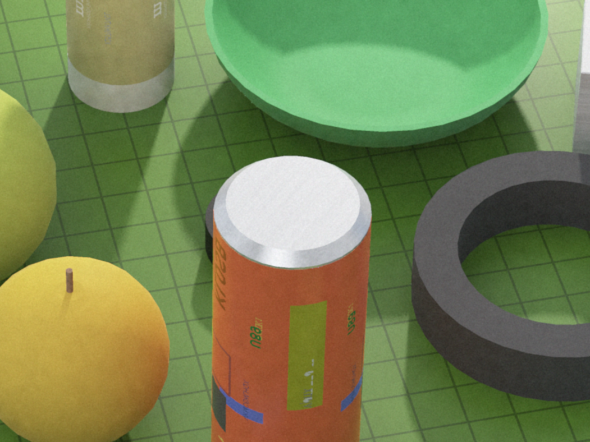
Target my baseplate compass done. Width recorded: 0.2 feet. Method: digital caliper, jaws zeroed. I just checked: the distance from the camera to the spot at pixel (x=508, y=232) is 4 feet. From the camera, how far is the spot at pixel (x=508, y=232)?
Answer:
4 feet
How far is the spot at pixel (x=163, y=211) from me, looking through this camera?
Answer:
About 4 feet
